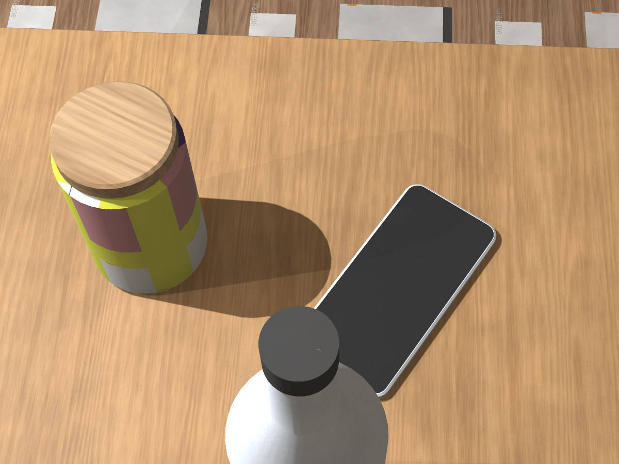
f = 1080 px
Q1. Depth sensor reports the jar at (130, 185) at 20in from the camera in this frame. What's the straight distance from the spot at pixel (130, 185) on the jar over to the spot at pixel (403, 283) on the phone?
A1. 6.9in

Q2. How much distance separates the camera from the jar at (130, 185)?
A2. 20in

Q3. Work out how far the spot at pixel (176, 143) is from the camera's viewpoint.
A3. 20.6in

